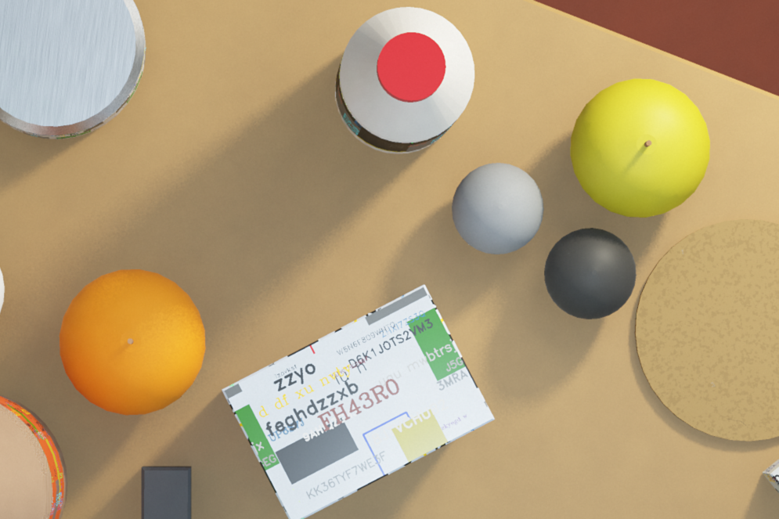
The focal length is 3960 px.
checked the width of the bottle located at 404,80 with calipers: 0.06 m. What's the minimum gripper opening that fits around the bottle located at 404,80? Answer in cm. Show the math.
True size ≈ 6.0 cm, as given
No estimate is needed, so the answer is 6.0 cm.
